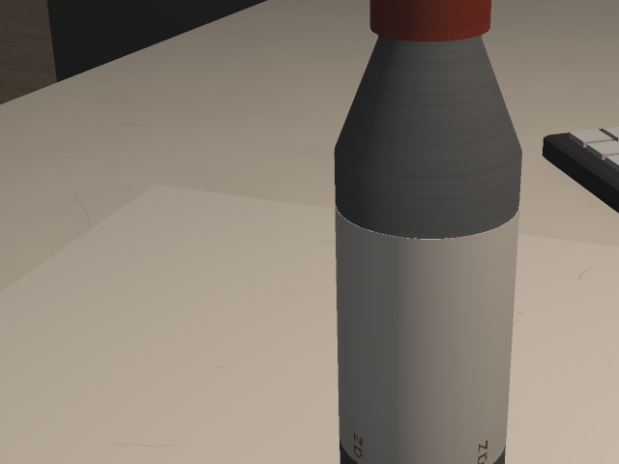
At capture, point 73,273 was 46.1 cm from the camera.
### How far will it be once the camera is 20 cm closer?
26.1 cm

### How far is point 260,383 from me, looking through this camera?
About 37.7 cm

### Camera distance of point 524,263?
About 45.8 cm

